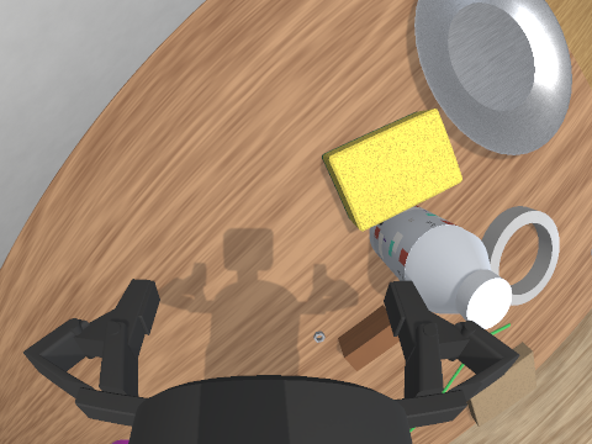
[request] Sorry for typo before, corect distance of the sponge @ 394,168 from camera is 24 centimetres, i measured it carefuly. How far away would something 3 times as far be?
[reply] 72 centimetres.
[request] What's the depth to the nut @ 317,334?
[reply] About 30.5 centimetres.
